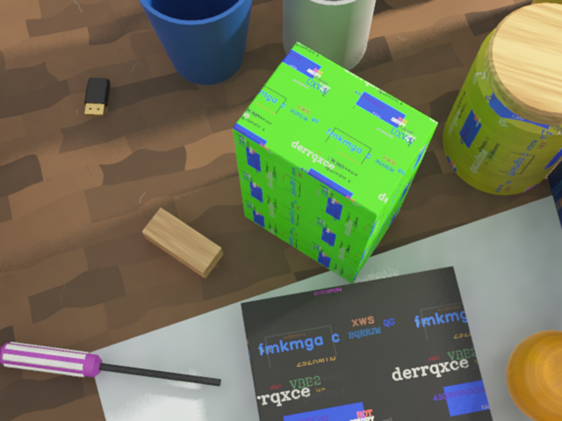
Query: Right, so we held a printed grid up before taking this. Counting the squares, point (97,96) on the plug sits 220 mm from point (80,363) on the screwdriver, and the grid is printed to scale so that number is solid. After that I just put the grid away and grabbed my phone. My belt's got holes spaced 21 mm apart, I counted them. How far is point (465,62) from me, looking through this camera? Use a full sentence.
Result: The z-distance from the camera to point (465,62) is 666 mm.
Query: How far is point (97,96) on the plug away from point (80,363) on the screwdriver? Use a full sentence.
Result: As the crow flies, point (97,96) on the plug to point (80,363) on the screwdriver is 220 mm.
